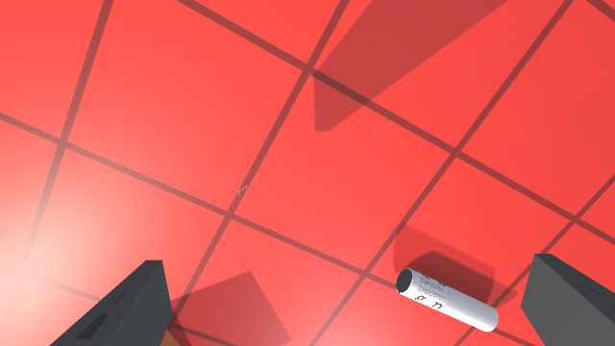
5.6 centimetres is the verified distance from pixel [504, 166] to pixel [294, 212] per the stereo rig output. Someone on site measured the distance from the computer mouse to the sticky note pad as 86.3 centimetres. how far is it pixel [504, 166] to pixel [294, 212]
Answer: 5.6 centimetres
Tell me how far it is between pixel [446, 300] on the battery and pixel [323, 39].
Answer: 7.8 centimetres
